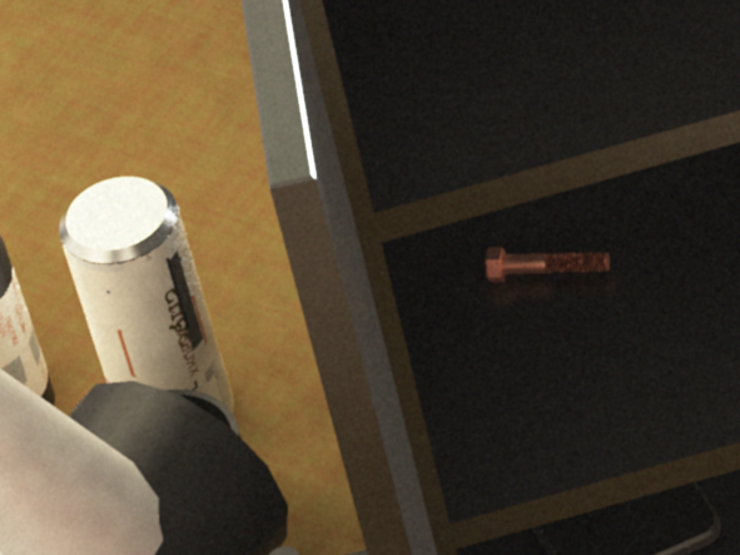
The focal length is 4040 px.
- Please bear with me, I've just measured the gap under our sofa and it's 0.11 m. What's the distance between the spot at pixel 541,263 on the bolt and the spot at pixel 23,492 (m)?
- 0.24 m
